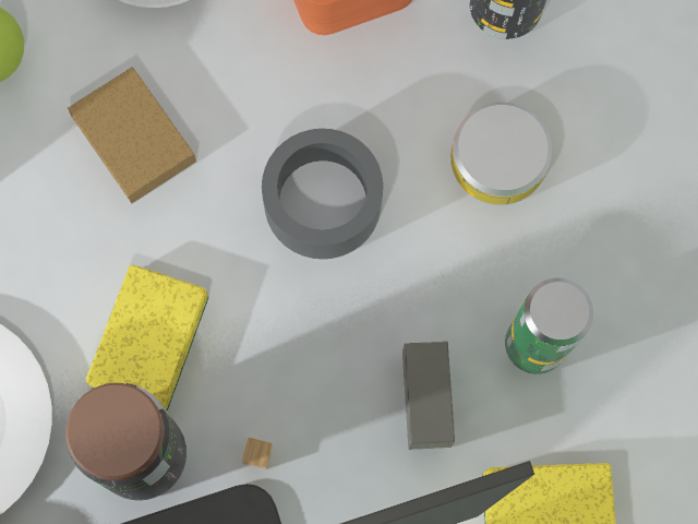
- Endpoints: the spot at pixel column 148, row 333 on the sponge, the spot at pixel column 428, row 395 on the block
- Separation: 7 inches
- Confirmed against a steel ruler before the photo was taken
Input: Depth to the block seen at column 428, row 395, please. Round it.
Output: ~34 inches
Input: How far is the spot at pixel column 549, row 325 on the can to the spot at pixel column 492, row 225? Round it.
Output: ~5 inches
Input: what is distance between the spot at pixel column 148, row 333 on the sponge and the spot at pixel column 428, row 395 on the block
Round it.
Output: 7 inches
